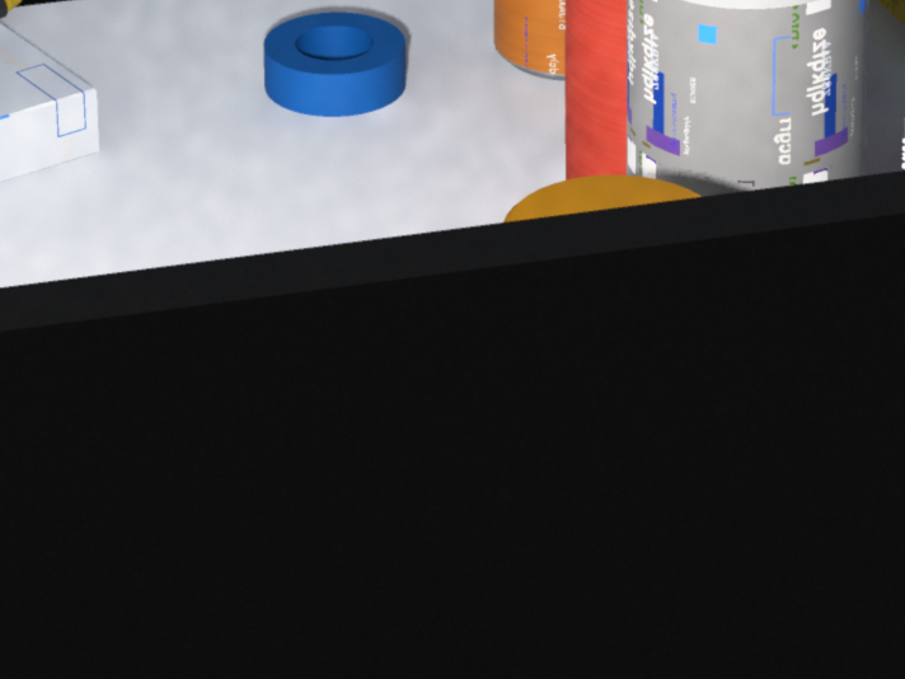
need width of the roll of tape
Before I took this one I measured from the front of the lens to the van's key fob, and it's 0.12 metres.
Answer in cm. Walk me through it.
Depth ≈ 239.4 cm
Opposite edges: (265, 64), (404, 64)
Span in pixels = 404 - 265 = 139 px
Focal length ≈ 5940 px
Physical span = depth × span in pixels / focal length = 239.4 × 139 / 5940 = 5.6 cm
